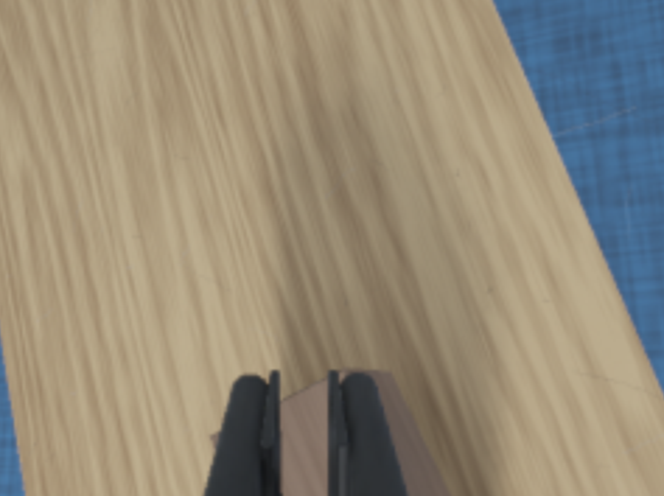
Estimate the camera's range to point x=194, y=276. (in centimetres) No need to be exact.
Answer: 29 cm
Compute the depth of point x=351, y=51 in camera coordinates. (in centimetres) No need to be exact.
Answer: 28 cm
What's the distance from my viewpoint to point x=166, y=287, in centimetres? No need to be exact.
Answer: 29 cm
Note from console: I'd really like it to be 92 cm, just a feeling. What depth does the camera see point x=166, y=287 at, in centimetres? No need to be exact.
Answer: 29 cm
